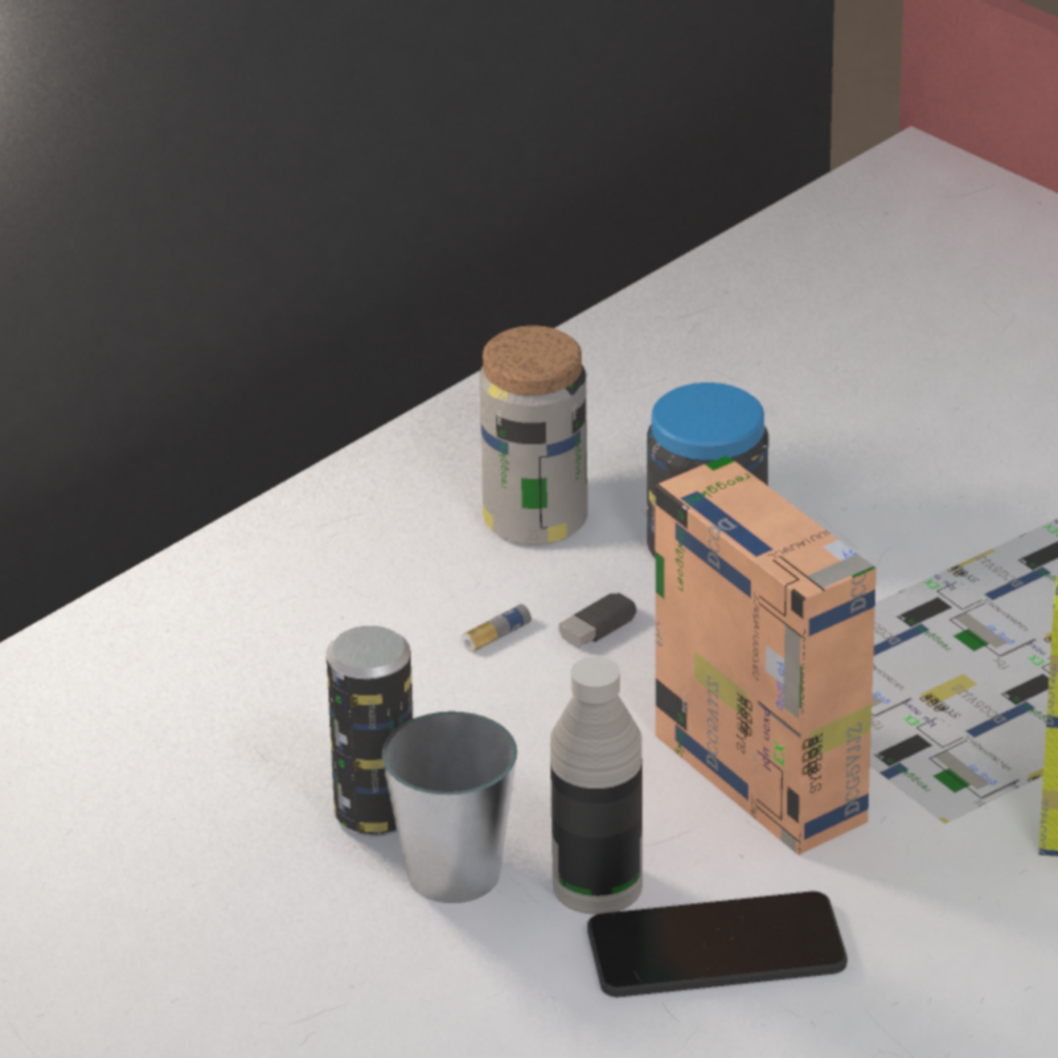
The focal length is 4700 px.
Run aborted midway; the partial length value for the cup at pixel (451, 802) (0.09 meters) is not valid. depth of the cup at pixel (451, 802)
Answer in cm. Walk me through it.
Actual span: about 11.9 cm
Edge pixels: (450, 712), (450, 902)
Apparent span = 902 - 712 = 190 px
Depth = focal length * actual span / apparent span = 4700 * 11.9 / 190 = 294.4 cm
